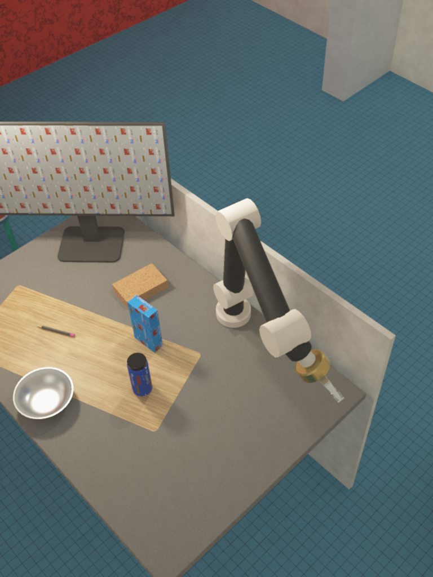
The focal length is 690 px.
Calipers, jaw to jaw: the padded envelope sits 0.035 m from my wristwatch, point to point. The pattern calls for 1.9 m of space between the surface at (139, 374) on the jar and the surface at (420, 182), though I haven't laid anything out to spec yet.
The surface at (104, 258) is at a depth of 2.4 m.
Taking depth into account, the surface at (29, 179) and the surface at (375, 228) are 1.9 m apart.
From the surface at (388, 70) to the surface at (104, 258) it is 2.8 m.
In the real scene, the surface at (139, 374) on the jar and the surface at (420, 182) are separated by 2.3 m, point to point.
